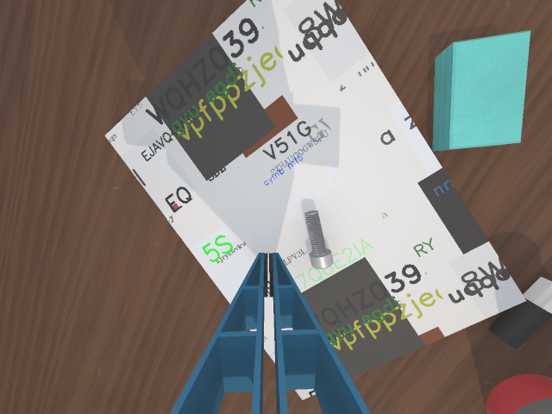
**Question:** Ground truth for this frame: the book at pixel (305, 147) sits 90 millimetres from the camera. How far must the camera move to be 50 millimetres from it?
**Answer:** 40 millimetres

